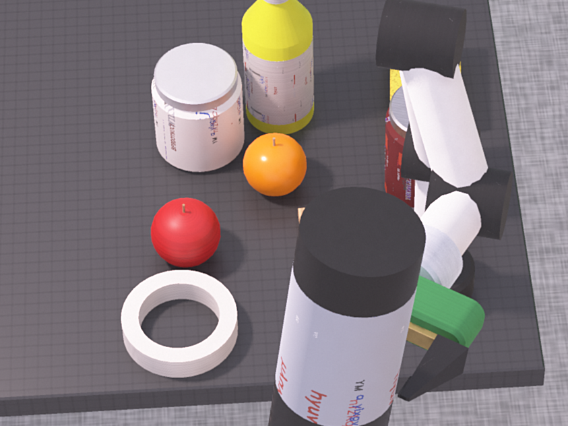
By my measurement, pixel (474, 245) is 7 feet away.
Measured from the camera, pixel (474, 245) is 7 feet away.
